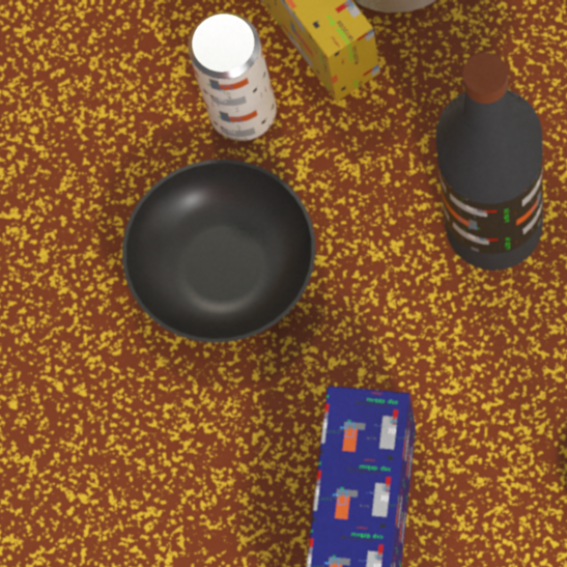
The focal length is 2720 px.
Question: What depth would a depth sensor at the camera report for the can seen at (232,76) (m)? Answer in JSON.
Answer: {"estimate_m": 2.01}

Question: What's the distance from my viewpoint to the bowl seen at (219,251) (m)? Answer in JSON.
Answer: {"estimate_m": 2.1}

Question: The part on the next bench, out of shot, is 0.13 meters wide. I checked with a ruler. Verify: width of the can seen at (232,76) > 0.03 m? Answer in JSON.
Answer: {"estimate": true}

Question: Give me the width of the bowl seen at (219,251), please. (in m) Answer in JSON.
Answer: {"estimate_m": 0.15}

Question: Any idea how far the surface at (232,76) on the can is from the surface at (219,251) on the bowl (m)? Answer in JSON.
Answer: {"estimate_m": 0.16}

